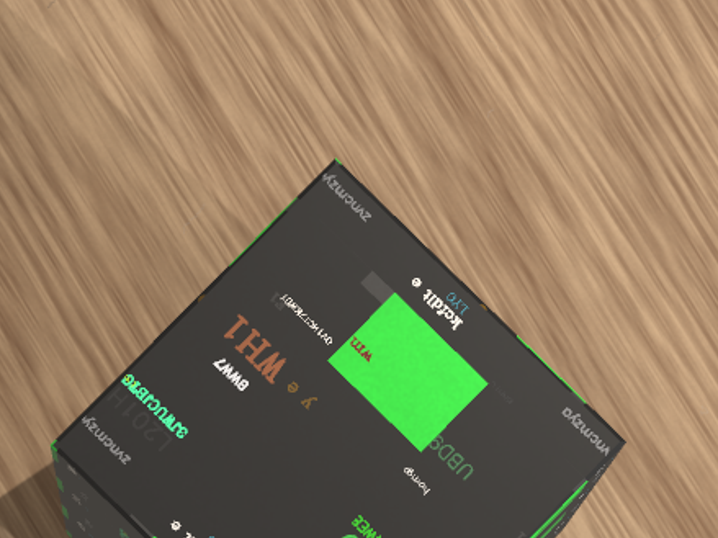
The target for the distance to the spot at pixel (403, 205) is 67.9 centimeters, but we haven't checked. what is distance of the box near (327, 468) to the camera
approx. 109.2 centimeters

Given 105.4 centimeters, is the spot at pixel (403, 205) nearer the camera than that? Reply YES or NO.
NO

